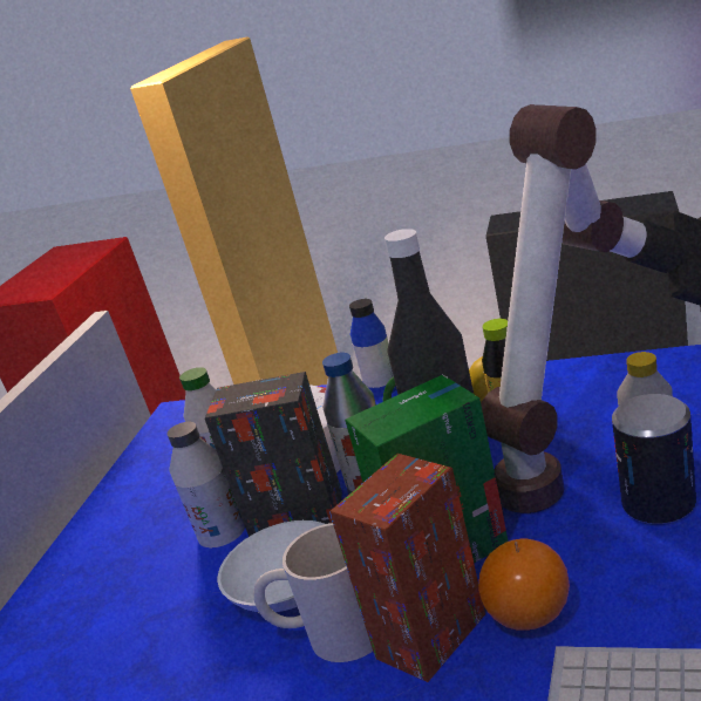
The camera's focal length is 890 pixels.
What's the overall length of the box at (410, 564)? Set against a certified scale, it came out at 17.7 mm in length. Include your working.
17.7 mm can't be right, so I'll go by the picture.
Distance ≈ 74.4 cm
Opposite edges: (382, 465), (444, 661)
Apparent size = √((444 - 382)² + (661 - 465)²) = 206 px
Physical size = distance × apparent size / focal length = 74.4 × 206 / 890 = 17.2 cm
